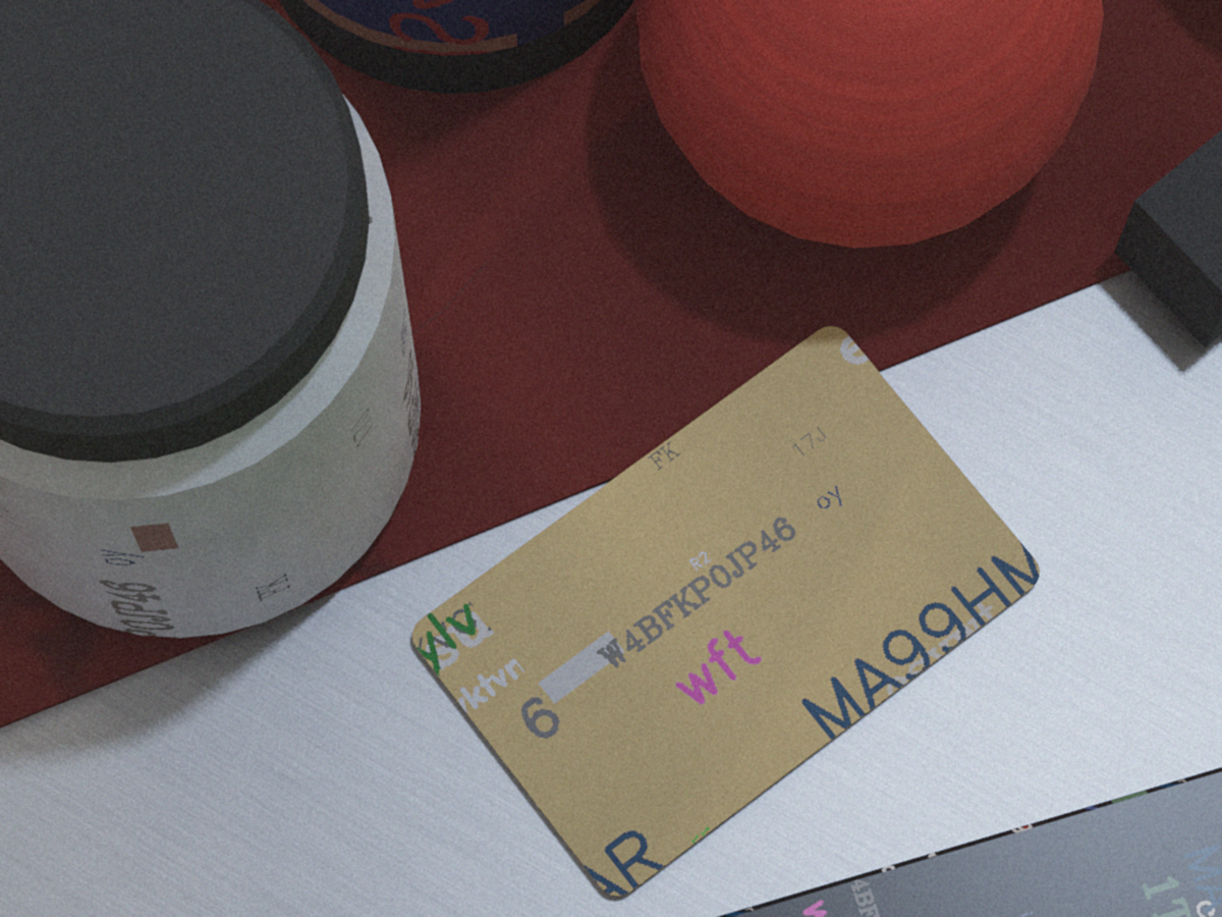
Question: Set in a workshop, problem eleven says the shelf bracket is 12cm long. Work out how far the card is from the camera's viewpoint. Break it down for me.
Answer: Physical size ≈ 5.4 cm
Endpoints: (625, 471), (829, 741)
Apparent size = √((829 − 625)² + (741 − 471)²) = 338 px
Focal length ≈ 3280 px
Depth = focal length × physical size / apparent size = 3280 × 5.4 / 338 = 52.4 cm
